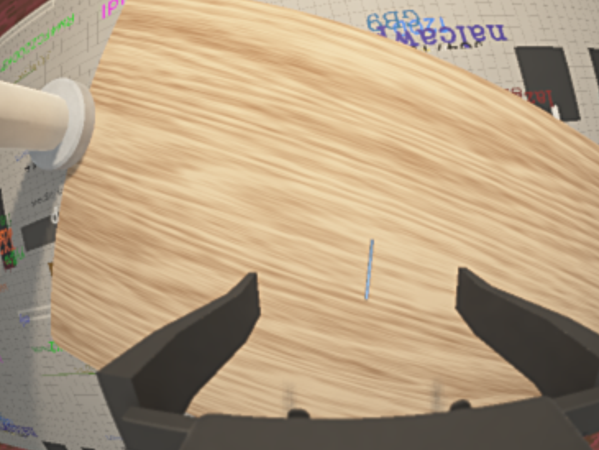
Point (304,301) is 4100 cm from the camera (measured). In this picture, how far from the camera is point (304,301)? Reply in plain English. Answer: That 4100 cm doesn't fit this picture. I'd estimate 28.6 cm.
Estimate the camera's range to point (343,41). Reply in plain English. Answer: Maybe 25.8 cm.
